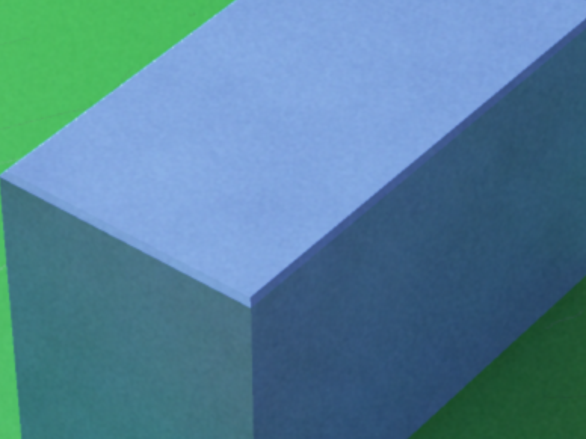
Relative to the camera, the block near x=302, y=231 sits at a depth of 42 centimetres.
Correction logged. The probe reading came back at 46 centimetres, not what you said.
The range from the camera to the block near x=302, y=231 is 46 centimetres.
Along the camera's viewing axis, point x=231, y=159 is 47 centimetres out.
